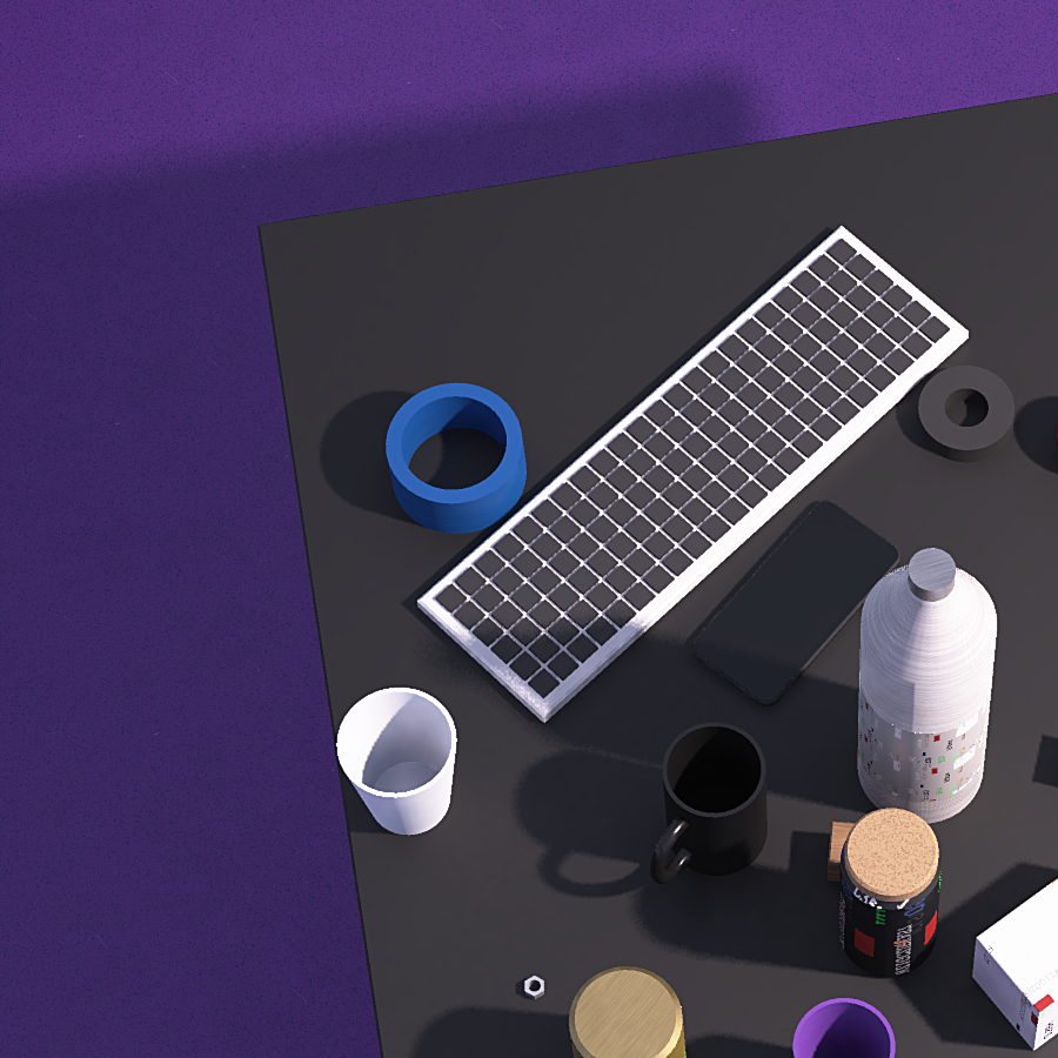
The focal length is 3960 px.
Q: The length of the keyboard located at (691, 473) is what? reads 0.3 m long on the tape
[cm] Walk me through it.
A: Actual size ≈ 30.0 cm (given)
Answer: 30.0 cm
